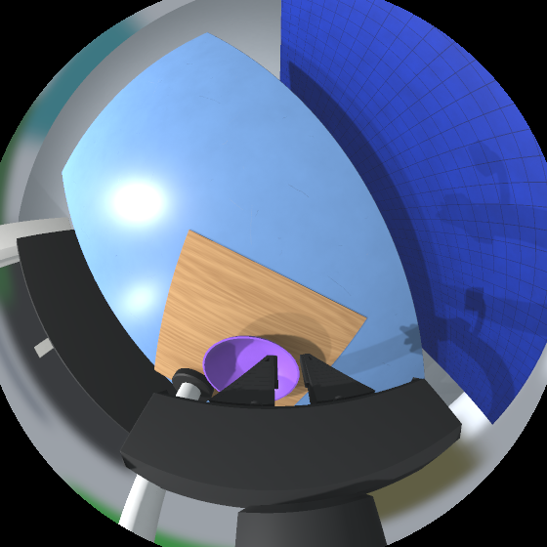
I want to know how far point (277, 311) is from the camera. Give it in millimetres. 267 mm
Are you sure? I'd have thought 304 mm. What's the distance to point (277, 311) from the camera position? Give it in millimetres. 267 mm
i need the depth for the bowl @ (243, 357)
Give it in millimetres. 285 mm
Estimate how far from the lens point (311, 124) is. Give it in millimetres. 201 mm
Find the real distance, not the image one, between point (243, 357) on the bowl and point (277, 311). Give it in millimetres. 106 mm
